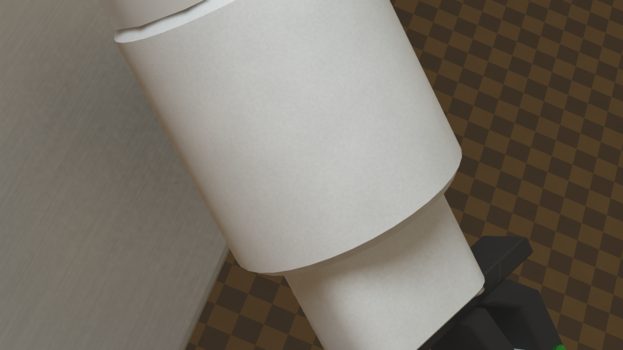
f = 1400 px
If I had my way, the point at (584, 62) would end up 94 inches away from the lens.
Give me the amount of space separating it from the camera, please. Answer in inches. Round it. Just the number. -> 80
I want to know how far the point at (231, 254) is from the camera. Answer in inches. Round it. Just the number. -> 66
